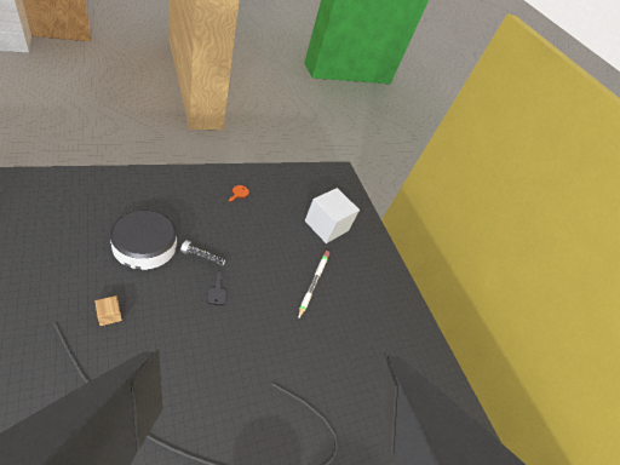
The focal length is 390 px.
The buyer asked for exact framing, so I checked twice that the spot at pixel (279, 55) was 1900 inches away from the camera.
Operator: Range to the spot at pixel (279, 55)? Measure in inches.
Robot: 1900 inches can't be right. It looks like about 90.8 inches.
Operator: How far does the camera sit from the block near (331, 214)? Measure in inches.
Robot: 24.7 inches
